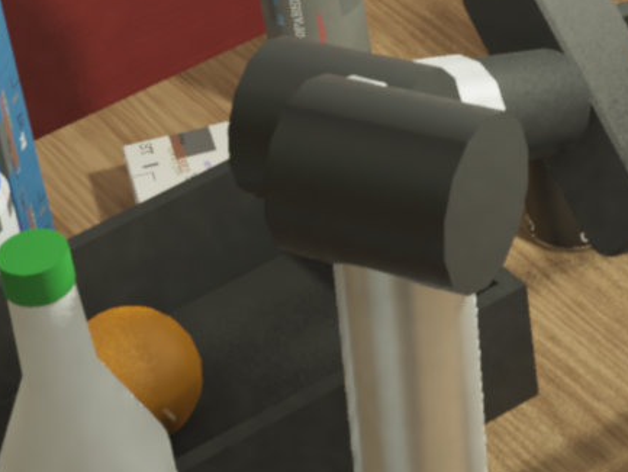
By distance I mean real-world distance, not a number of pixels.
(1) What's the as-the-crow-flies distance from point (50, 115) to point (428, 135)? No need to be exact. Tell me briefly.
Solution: Around 108 cm.
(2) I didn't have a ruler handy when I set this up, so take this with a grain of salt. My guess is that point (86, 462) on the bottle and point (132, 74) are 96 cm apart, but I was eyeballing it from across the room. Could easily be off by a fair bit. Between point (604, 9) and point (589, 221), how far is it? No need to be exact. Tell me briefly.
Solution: Straight line: 10 cm.
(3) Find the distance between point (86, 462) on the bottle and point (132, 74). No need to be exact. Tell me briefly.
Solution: roughly 91 cm
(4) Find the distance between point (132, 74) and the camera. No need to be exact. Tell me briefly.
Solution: The depth is 208 cm.
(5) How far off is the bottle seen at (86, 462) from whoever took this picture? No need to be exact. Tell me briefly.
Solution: It's 120 cm away.
